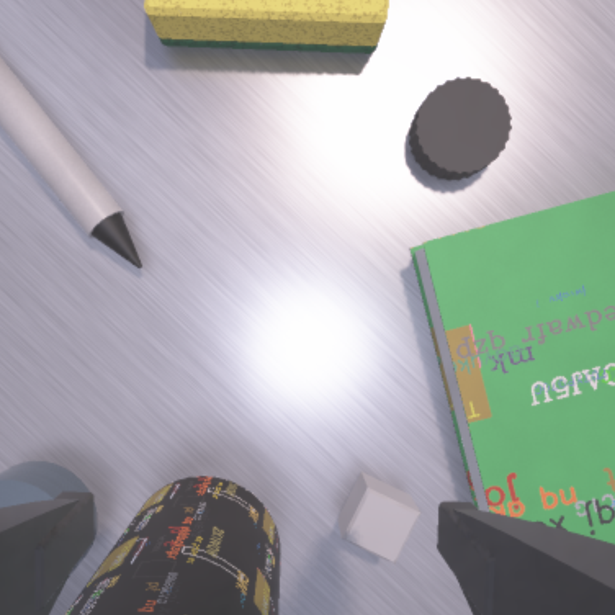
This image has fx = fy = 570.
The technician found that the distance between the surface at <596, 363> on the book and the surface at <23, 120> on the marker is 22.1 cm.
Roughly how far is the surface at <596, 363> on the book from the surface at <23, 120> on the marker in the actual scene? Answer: 22.1 cm
